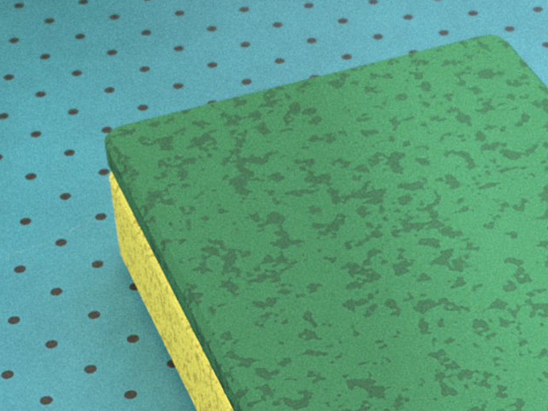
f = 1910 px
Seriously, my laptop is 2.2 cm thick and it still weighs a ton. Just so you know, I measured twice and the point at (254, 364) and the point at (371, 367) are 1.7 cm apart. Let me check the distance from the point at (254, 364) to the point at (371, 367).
Straight line: 1.7 cm.
